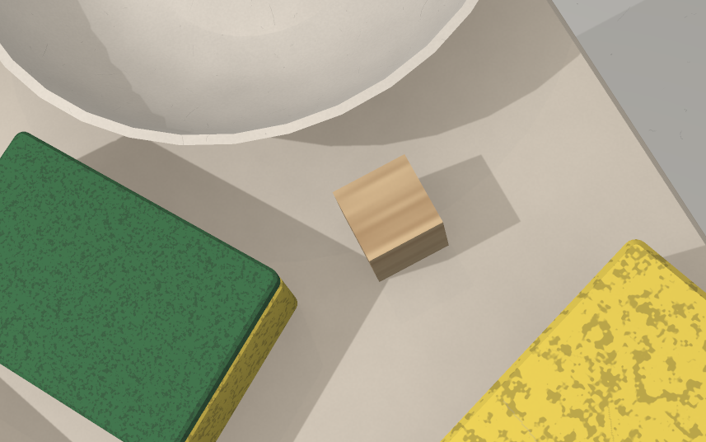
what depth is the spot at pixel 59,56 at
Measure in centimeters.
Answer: 37.7
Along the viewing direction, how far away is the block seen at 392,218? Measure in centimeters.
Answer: 34.9
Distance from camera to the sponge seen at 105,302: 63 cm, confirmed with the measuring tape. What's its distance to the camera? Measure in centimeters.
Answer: 63
